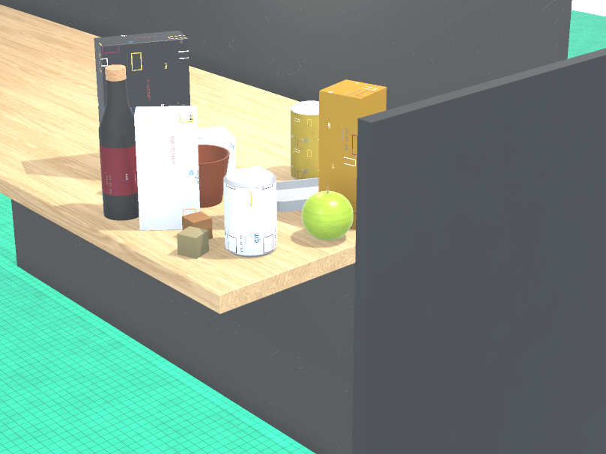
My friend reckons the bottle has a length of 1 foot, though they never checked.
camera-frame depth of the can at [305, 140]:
6.4 feet
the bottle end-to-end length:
0.8 feet
